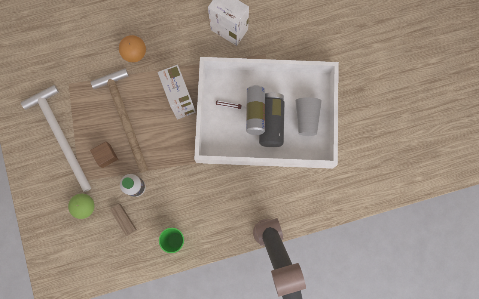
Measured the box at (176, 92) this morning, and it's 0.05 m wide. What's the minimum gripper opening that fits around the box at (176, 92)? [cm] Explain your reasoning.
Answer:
Real size ≈ 5.0 cm (from the question)
No estimate is needed, so the answer is 5.0 cm.
